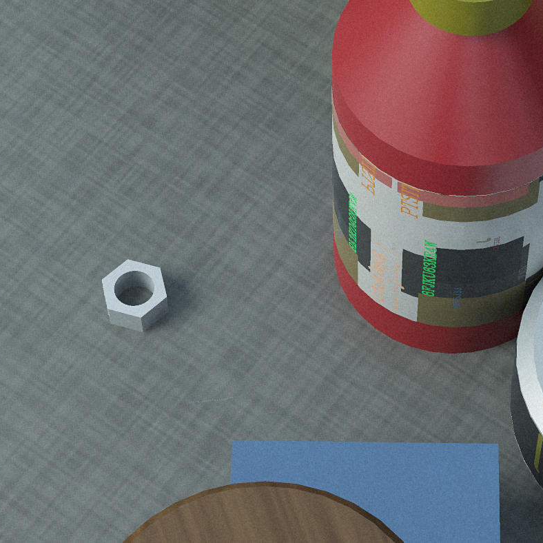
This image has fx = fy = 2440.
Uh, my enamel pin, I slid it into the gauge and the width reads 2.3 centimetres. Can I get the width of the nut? Around 1.6 centimetres.
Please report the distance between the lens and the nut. Around 66.2 centimetres.
